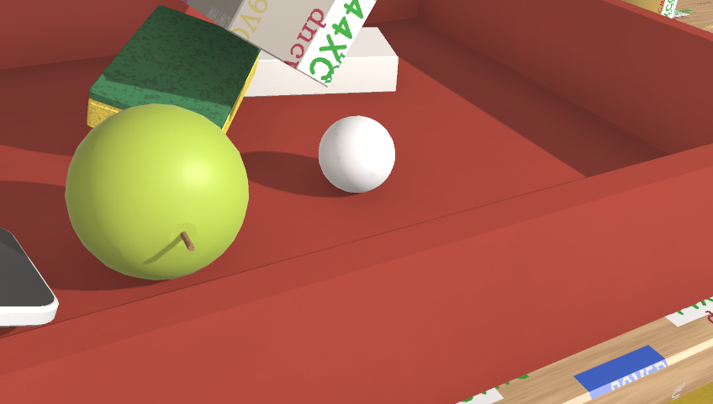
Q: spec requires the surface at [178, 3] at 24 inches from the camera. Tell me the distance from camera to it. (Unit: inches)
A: 20.5 inches
